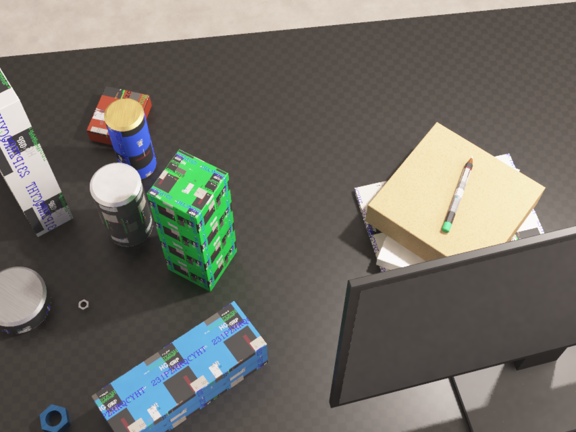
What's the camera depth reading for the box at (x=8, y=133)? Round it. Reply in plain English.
About 40 inches from the camera.
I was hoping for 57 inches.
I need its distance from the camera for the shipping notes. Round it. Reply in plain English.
Looks like 40 inches.
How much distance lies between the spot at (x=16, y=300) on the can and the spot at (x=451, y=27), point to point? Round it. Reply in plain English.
Approximately 31 inches.
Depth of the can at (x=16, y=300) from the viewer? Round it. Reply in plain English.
It's roughly 45 inches from the lens.
